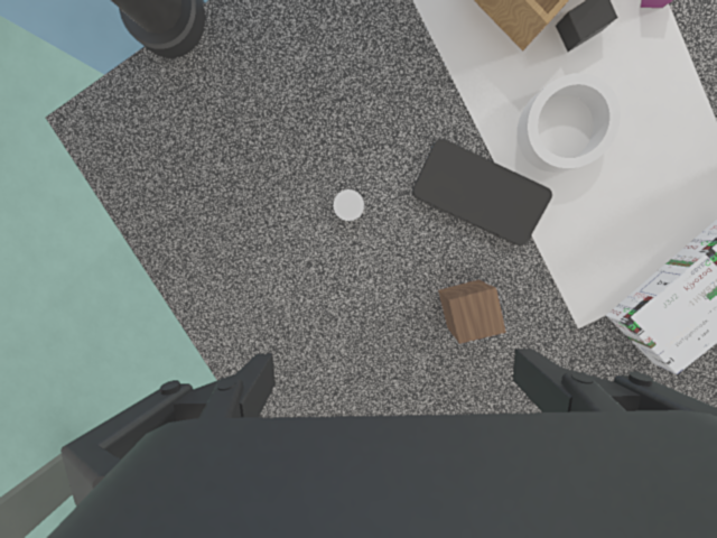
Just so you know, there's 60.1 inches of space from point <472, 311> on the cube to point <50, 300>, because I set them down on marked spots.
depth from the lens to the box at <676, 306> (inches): 13
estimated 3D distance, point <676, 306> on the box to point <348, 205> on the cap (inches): 15.7
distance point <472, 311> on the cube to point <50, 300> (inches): 60.1
